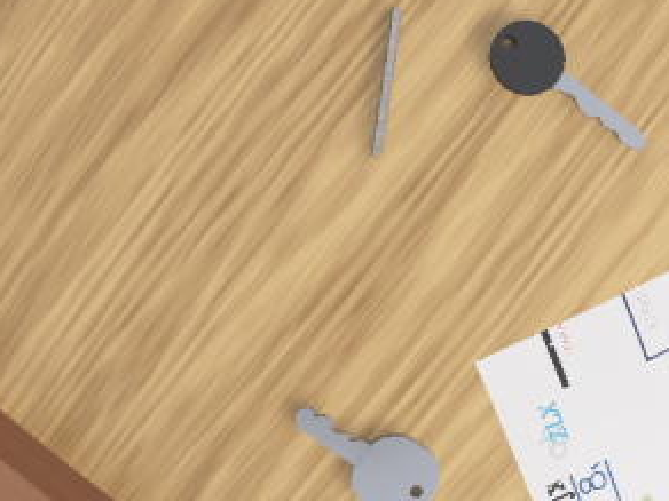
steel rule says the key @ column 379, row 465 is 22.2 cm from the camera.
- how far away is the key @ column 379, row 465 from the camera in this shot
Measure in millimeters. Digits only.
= 222
